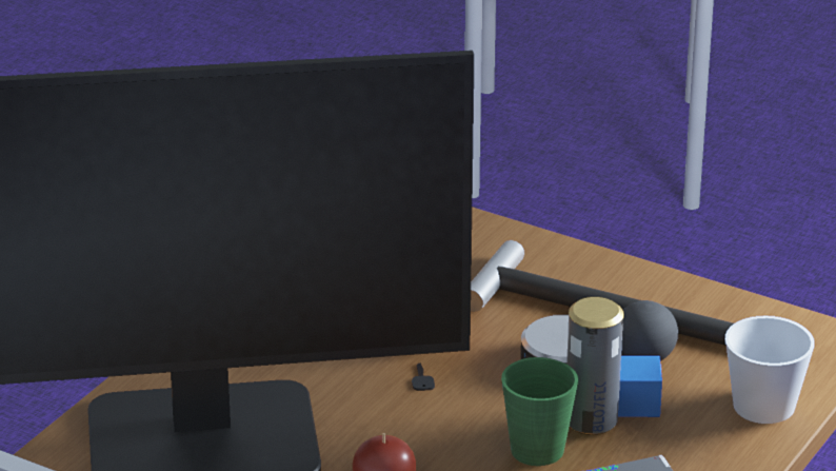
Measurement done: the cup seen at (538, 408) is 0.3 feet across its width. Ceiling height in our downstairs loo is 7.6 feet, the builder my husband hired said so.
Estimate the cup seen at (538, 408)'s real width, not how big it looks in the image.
0.3 feet.
